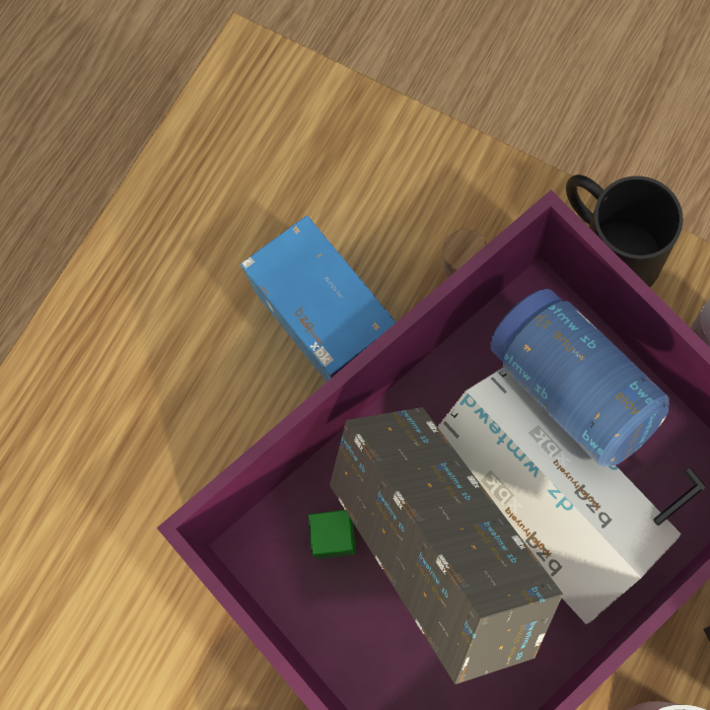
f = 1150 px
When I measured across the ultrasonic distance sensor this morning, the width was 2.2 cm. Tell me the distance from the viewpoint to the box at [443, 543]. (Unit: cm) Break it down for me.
Physical span ≈ 9.3 cm
Edges: (386, 573), (495, 504)
Span in the image = sqrt((495 - 386)^2 + (573 - 504)^2) = 129 px
Depth = focal length * physical span / span in the image = 1150 * 9.3 / 129 = 82.9 cm
